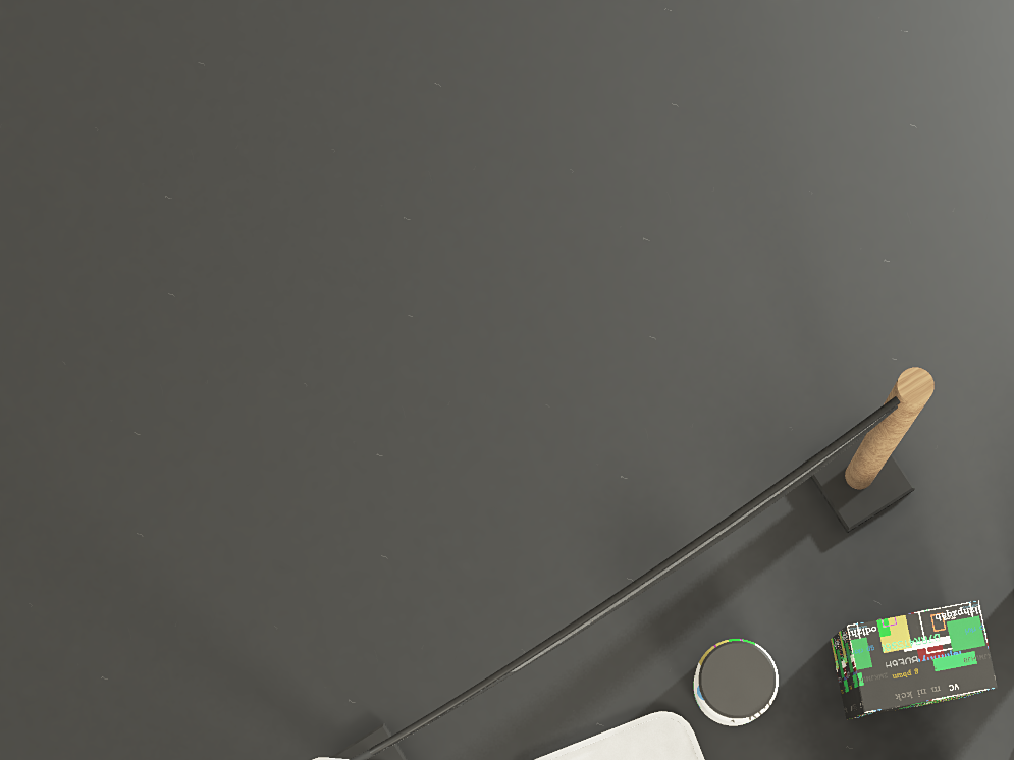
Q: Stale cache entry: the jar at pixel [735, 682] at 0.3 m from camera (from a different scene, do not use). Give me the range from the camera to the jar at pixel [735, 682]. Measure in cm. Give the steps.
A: Real span ≈ 6.2 cm
Edges: (694, 682), (778, 682)
Span in pixels = 778 - 694 = 84 px
Focal length ≈ 2230 px
Depth = focal length · real span / span in pixels = 2230 · 6.2 / 84 = 164.6 cm
